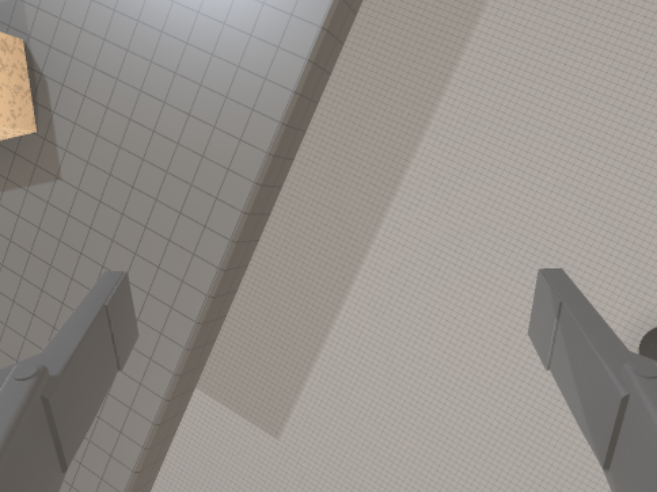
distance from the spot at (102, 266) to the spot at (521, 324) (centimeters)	93
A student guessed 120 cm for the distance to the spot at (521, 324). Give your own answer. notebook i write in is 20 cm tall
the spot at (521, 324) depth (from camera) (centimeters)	111
